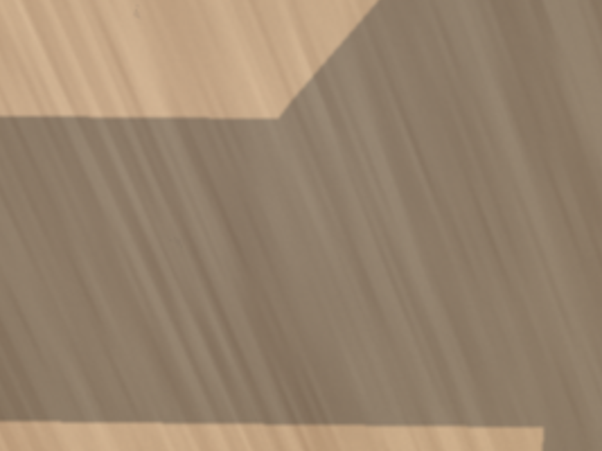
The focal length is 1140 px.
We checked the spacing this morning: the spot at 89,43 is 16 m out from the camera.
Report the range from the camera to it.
That 16 m doesn't fit this picture. I'd estimate 16 centimeters.
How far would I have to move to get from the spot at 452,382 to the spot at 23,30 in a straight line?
About 8 centimeters apart.
